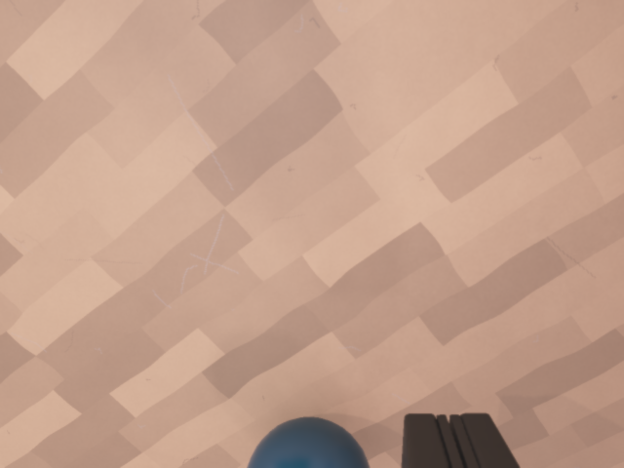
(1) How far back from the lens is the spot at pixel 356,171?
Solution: 12.8 cm
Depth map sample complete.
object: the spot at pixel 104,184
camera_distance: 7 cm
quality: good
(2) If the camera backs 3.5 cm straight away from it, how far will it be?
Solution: 10.5 cm
